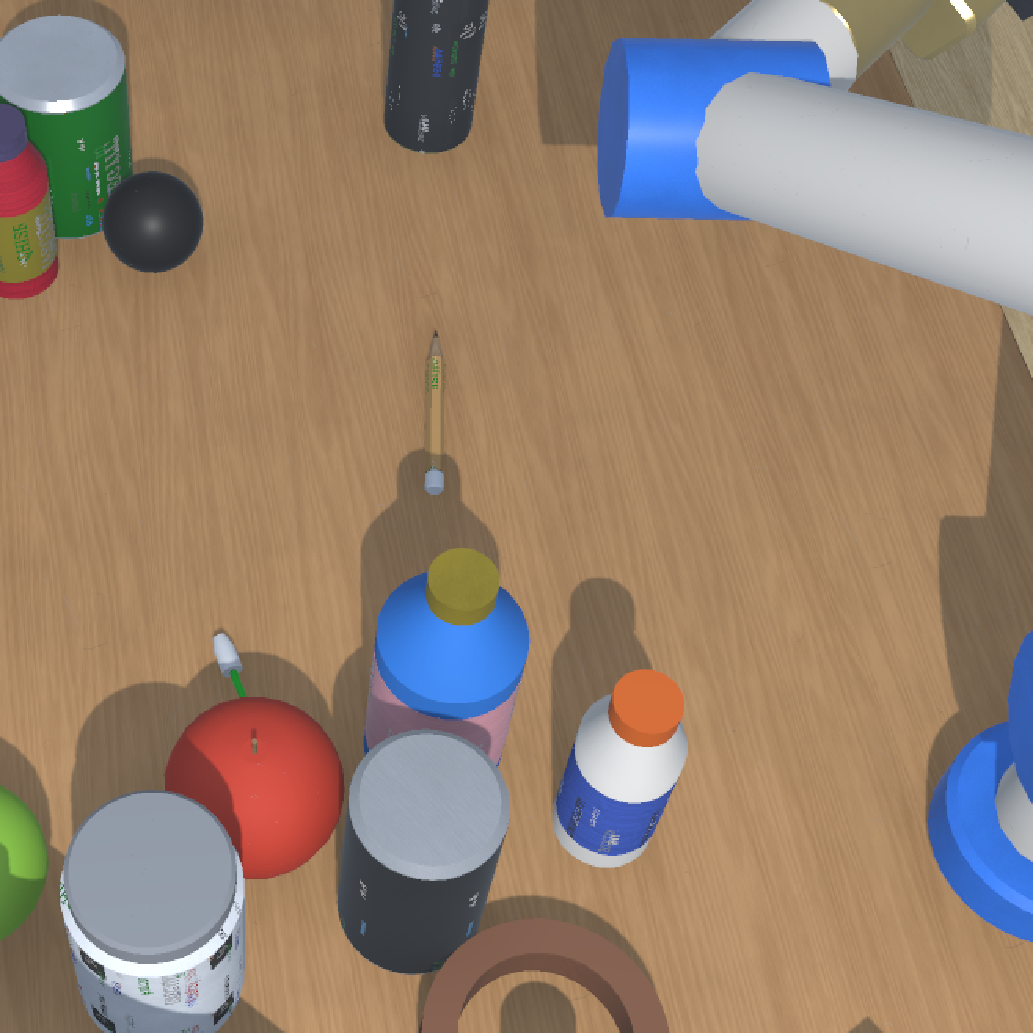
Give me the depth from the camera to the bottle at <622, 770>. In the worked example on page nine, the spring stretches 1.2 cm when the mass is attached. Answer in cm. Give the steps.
Actual size ≈ 4.6 cm
Edge pixels: (574, 746), (673, 790)
Size in the image = √((673 − 574)² + (790 − 746)²) = 108 px
Focal length ≈ 1880 px
Depth = focal length × actual size / size in the image = 1880 × 4.6 / 108 = 80.1 cm
